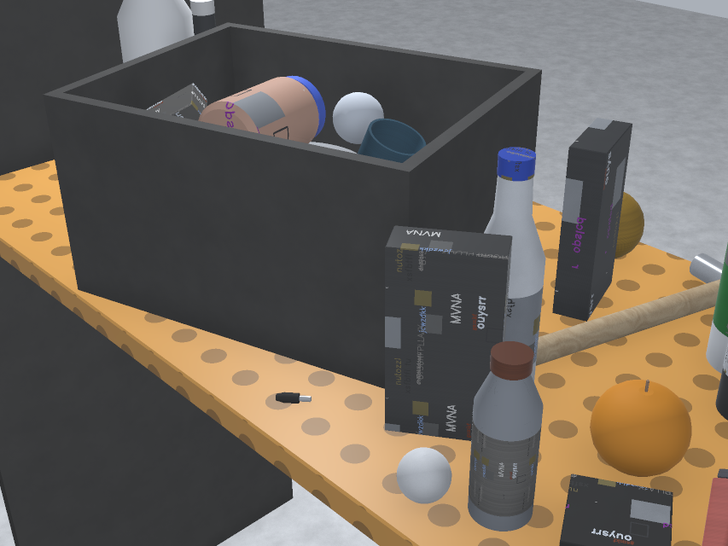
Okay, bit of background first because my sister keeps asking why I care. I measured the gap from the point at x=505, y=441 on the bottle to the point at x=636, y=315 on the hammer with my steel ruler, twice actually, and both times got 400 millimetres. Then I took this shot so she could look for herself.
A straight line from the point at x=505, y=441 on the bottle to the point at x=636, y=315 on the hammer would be 400 millimetres long.
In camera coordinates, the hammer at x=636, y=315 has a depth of 1180 millimetres.
